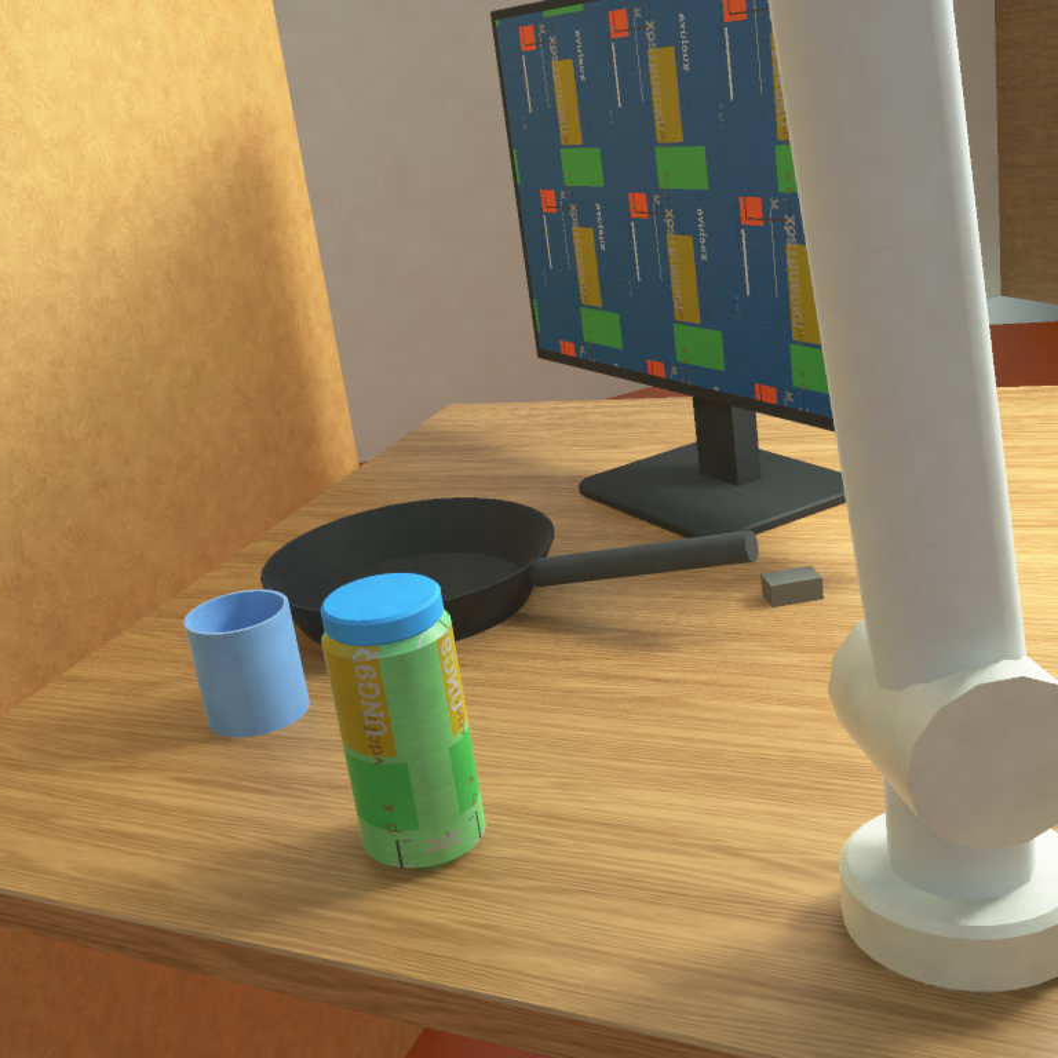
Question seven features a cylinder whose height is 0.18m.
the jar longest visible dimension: 0.163m.
